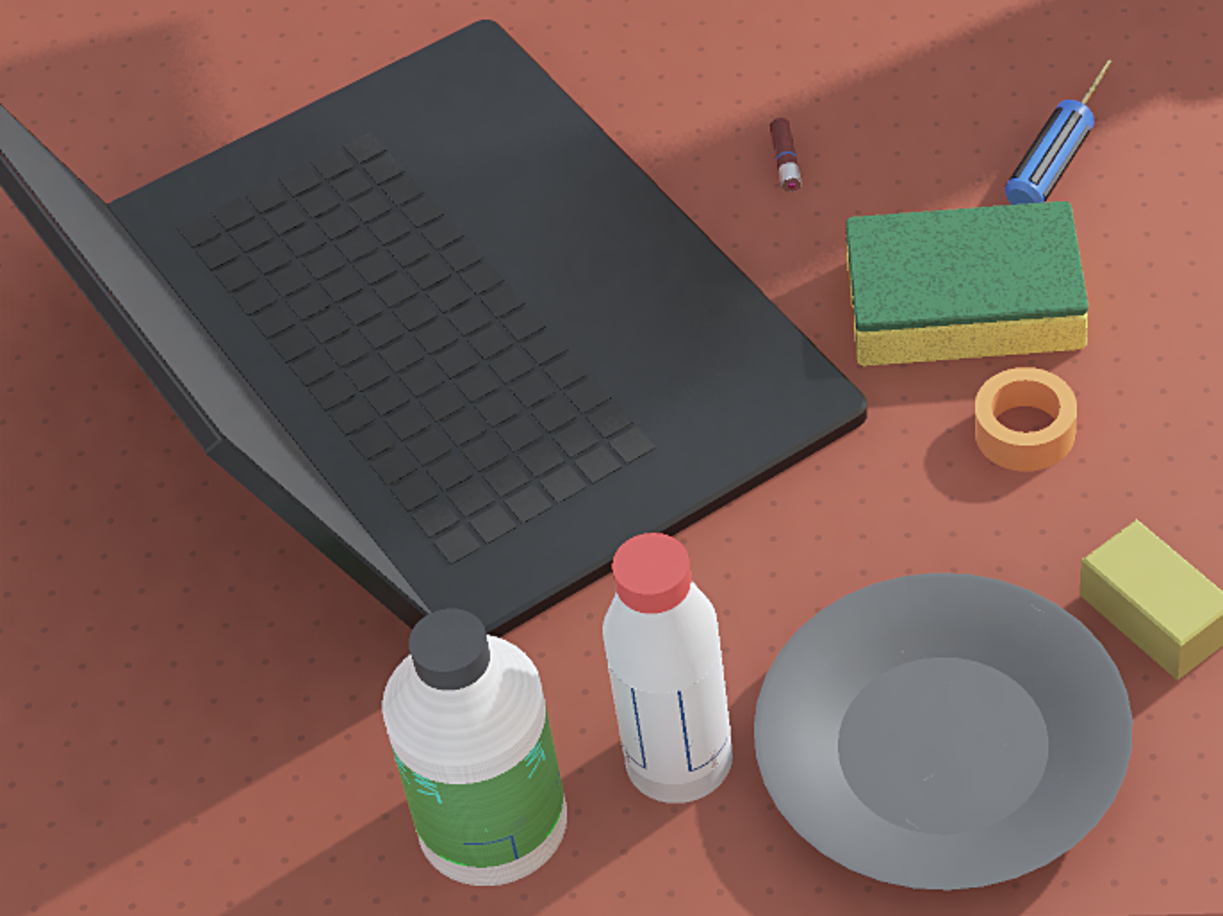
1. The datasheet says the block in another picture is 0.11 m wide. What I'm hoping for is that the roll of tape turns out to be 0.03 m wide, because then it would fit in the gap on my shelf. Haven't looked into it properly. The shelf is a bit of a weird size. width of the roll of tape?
Roughly 0.05 m.
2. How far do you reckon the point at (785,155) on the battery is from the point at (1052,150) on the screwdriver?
Roughly 0.14 m.
